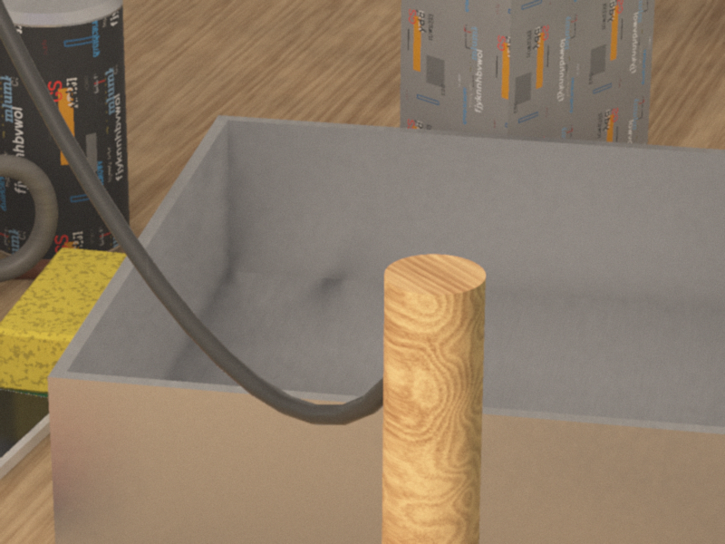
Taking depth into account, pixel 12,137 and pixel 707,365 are 33 centimetres apart.
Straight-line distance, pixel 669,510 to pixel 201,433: 17 centimetres.
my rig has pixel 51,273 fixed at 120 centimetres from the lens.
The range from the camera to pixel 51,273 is 120 centimetres.
